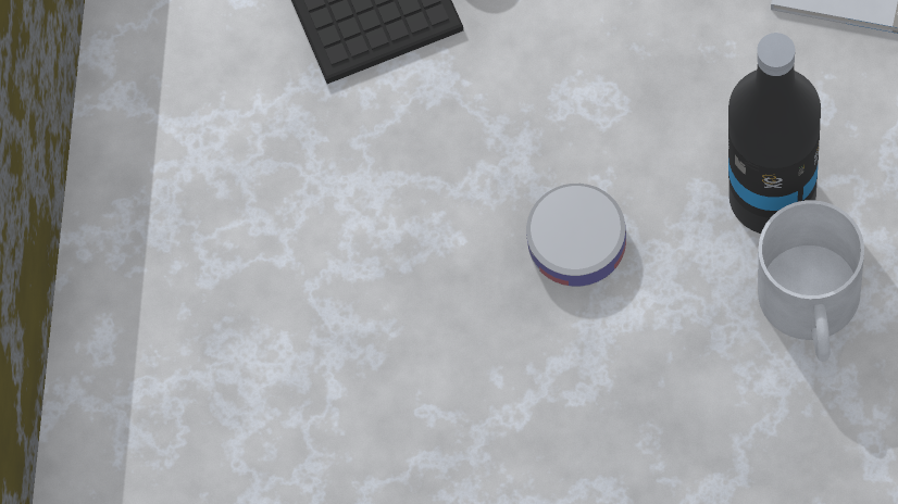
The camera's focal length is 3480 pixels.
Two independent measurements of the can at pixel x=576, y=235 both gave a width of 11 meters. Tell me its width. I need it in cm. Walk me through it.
11 meters can't be right, so I'll go by the picture.
Depth ≈ 296.9 cm
Edges: (526, 235), (625, 235)
Apparent size = 625 − 526 = 99 px
Actual size = depth × apparent size / focal length = 296.9 × 99 / 3480 = 8.4 cm
